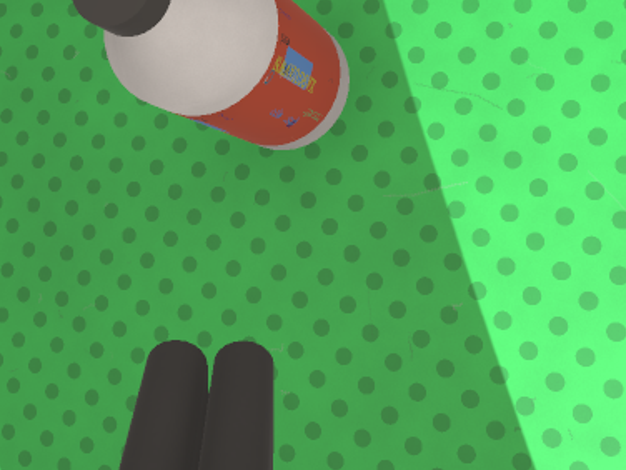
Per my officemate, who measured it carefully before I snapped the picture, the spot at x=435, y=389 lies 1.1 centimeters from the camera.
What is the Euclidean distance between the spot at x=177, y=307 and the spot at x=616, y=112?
22.2 centimeters
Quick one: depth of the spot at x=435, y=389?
About 40.2 centimeters, going by the photo. Is 1.1 centimeters a typo?
